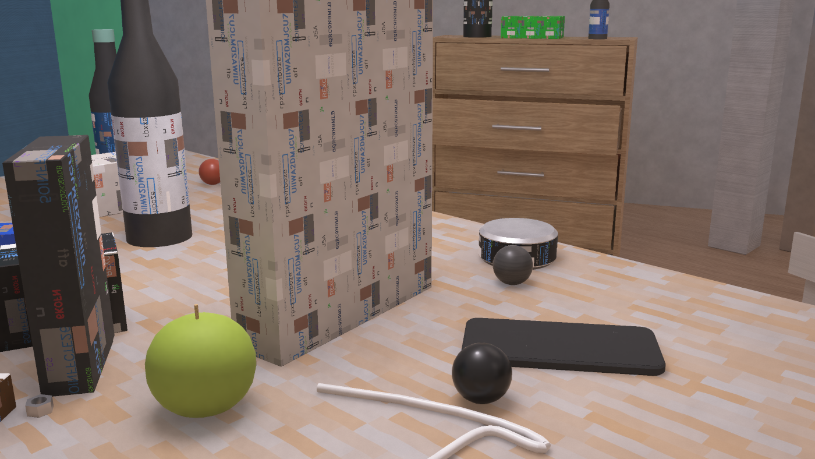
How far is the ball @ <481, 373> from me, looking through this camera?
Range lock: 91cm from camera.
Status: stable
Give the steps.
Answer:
Distance = 91.0 cm (given)
So the depth is 91.0 cm.
